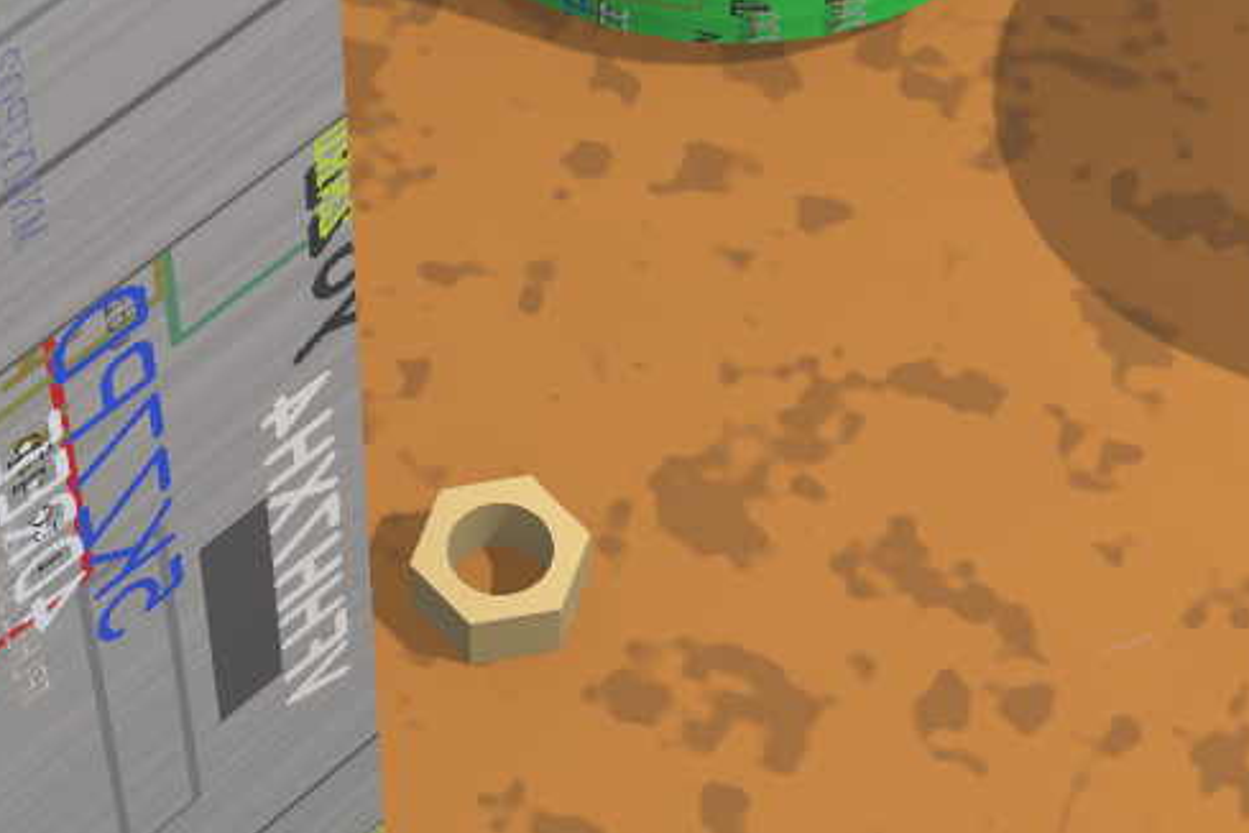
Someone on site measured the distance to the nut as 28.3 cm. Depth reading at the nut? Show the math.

Depth ≈ 28.3 cm (your figure)
There's nothing to calculate: the depth is 28.3 cm.
